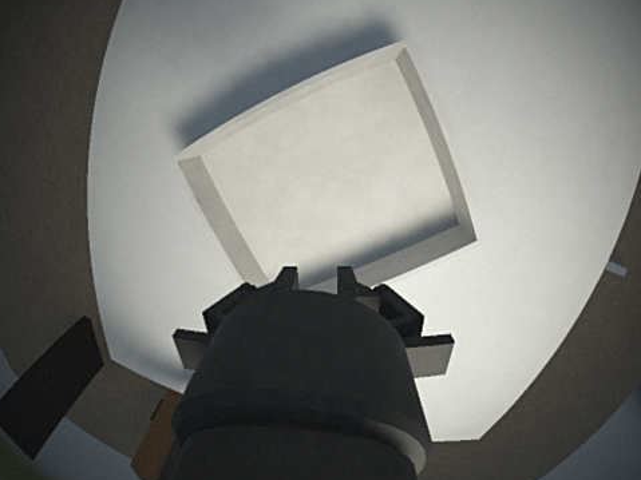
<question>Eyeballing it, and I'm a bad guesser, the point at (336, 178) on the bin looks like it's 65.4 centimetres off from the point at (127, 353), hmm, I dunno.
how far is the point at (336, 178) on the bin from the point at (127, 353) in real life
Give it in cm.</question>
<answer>59.2 cm.</answer>
